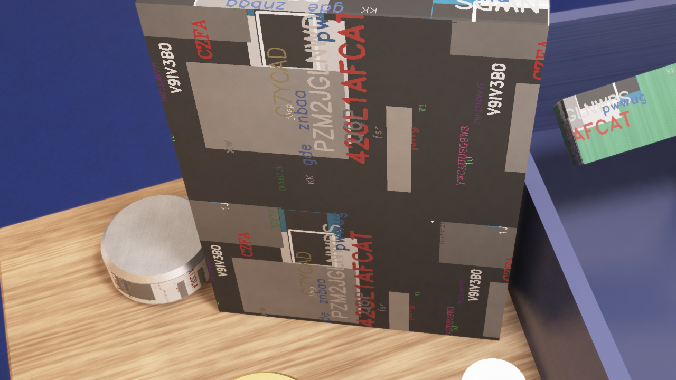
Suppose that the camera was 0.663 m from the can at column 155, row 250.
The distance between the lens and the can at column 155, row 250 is 0.663 m.
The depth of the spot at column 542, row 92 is 0.734 m.
